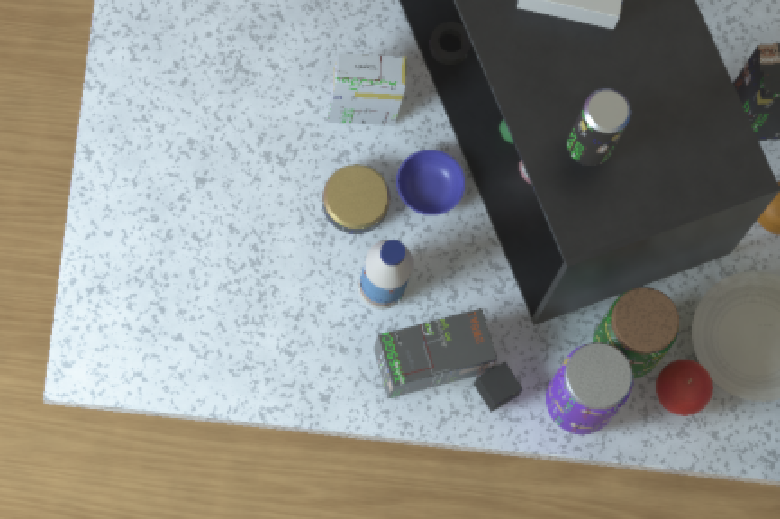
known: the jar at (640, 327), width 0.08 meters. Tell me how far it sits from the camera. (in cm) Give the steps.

Actual size = 8.0 cm (from the question)
Edge pixels: (613, 303), (665, 350)
Size in pixels = √((665 − 613)² + (350 − 303)²) = 70 px
Focal length ≈ 2710 px
Distance from the camera = focal length × actual size ÷ size in pixels = 2710 × 8.0 ÷ 70 = 309.7 cm
